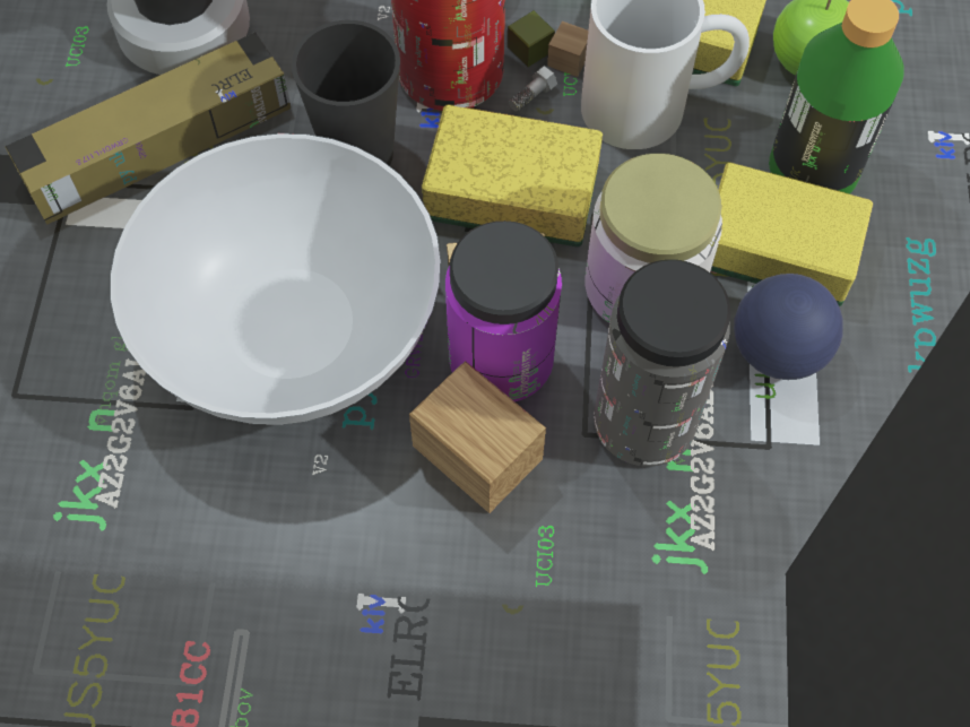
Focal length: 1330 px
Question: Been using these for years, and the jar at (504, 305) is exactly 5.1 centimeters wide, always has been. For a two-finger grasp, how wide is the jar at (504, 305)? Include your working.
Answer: Actual size = 5.1 cm, as given
No estimate is needed, so the answer is 5.1 cm.
